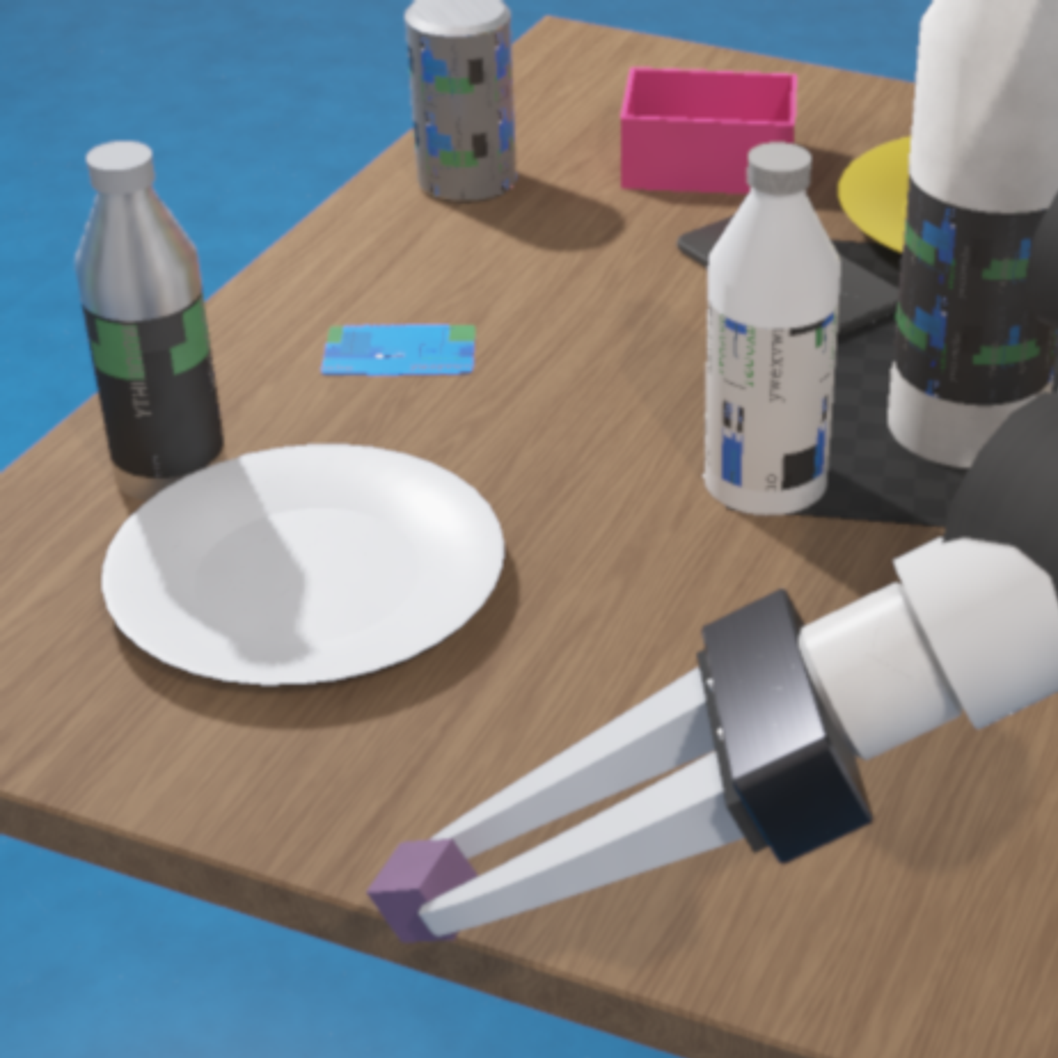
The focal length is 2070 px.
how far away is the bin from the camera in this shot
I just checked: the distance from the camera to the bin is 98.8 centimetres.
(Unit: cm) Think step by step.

Depth ≈ 98.8 cm (your figure)
There's nothing to calculate: the depth is 98.8 cm.
